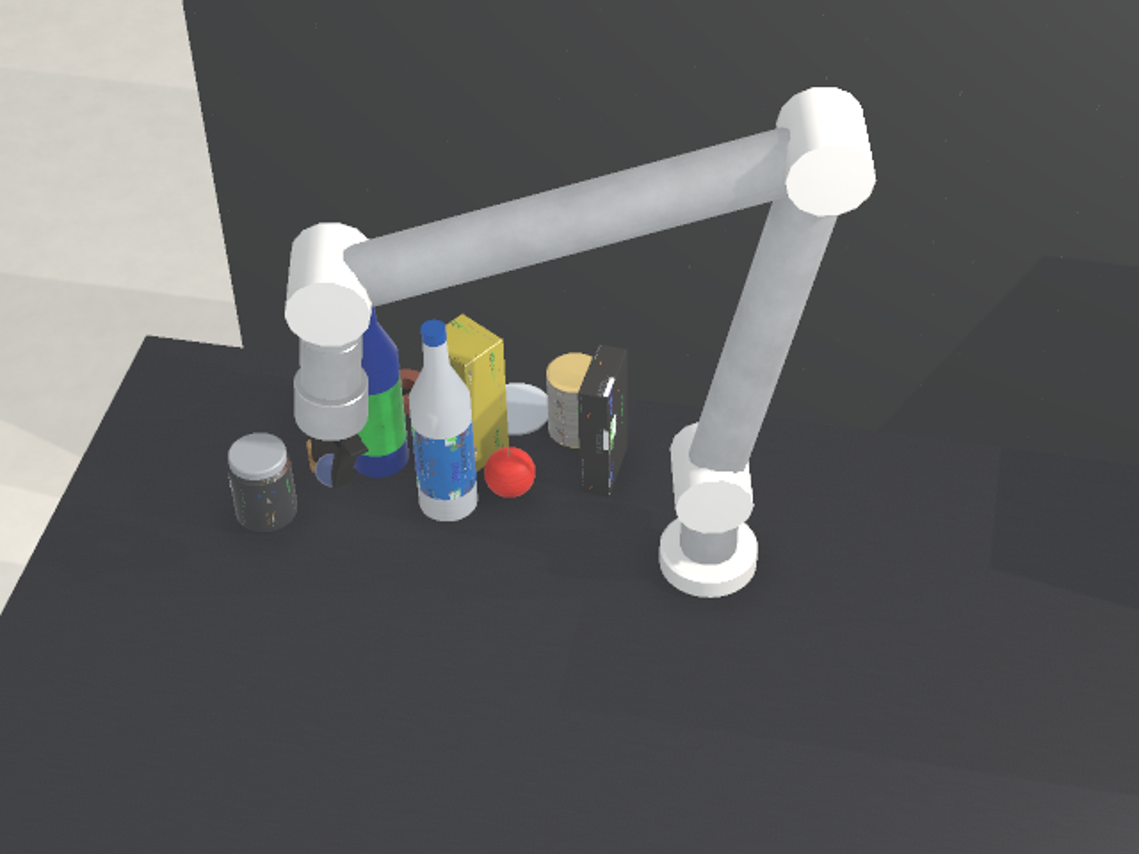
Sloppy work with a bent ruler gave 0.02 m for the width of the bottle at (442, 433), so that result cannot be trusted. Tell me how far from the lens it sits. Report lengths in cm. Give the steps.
Actual span ≈ 7.2 cm
Opposite edges: (412, 423), (471, 418)
Apparent span = sqrt((471 - 412)^2 + (423 - 418)^2) = 59 px
Focal length ≈ 2100 px
Depth = focal length * actual span / apparent span = 2100 * 7.2 / 59 = 256.3 cm
